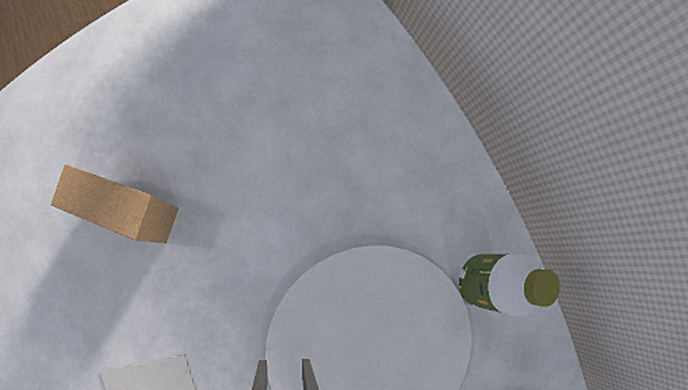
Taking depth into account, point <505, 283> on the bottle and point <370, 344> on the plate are 0.148 m apart.
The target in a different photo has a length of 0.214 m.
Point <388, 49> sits 0.419 m from the camera.
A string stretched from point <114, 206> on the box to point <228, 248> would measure 0.125 m.
